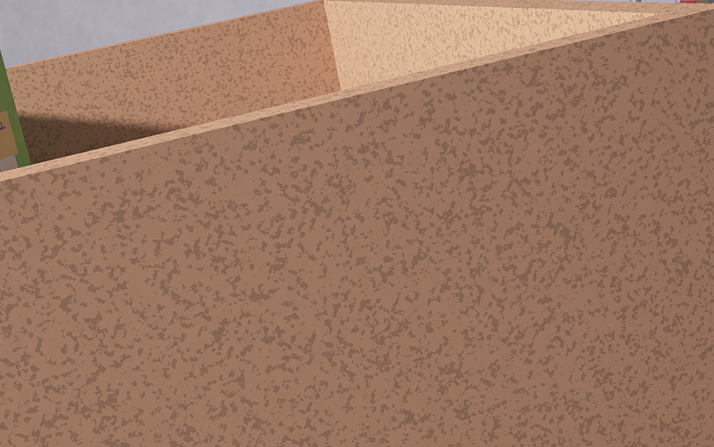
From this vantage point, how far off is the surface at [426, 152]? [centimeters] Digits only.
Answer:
25.7
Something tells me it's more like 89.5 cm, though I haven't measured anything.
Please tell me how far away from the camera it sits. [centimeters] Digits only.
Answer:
25.7
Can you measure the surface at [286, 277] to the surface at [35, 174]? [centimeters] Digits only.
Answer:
5.5
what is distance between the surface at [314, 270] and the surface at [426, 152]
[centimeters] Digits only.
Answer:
3.4
